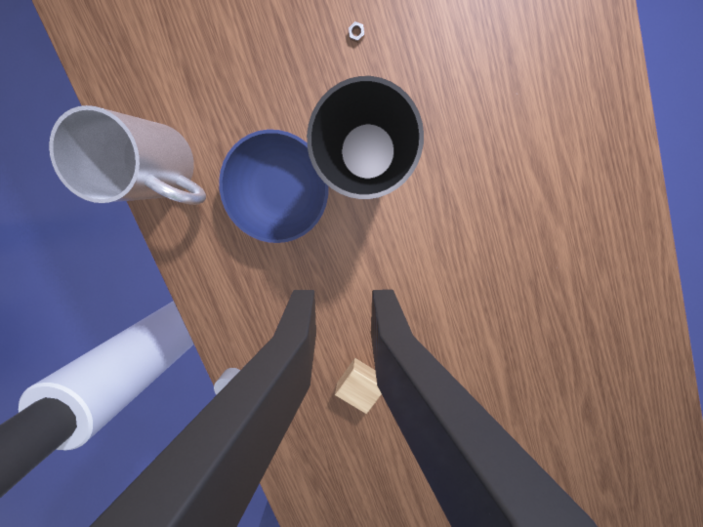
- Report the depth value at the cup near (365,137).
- around 33.1cm
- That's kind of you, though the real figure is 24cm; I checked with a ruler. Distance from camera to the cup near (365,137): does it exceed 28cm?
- no
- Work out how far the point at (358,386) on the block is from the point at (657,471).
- around 25.5cm
